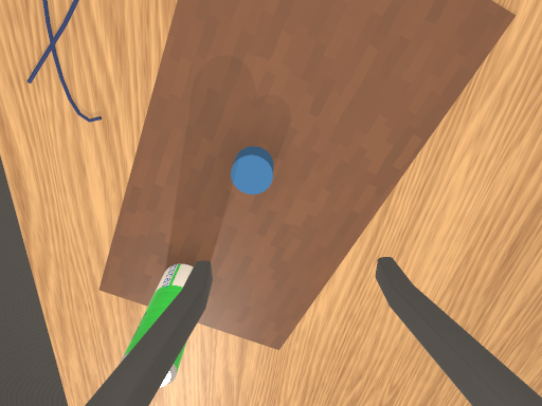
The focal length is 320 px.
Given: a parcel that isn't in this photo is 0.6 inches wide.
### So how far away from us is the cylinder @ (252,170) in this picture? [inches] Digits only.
12.3

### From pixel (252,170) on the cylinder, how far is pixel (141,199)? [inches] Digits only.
5.6

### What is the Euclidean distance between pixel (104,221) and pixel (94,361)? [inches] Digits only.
10.5

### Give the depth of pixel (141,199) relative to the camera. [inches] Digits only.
14.3

